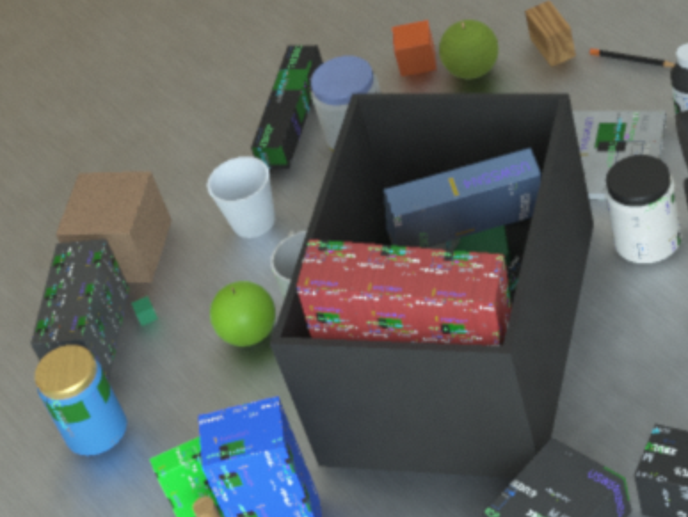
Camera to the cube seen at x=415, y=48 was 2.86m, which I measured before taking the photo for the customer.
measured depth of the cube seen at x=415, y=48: 2.86m
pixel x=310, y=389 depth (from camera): 2.31m
